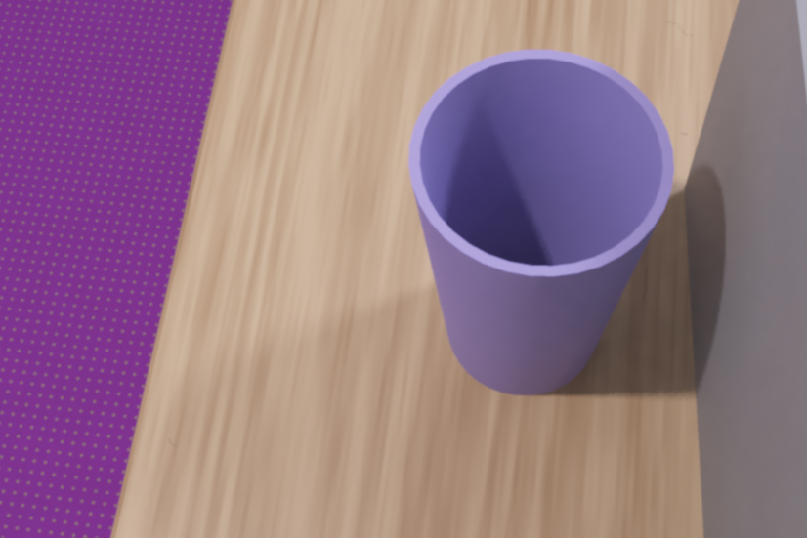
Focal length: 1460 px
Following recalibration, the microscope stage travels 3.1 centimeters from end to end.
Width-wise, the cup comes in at 6.9 centimeters.
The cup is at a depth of 46.8 centimeters.
